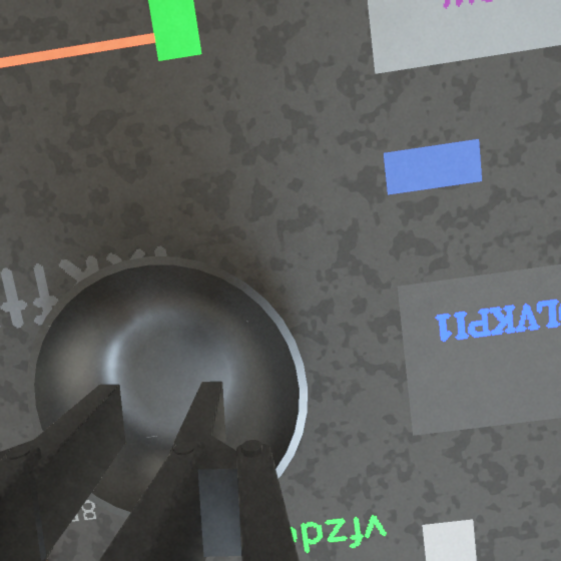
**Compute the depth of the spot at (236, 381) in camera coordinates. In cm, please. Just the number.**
17.3

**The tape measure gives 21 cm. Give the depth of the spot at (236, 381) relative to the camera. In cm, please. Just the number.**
21

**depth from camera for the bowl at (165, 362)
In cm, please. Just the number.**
20.9

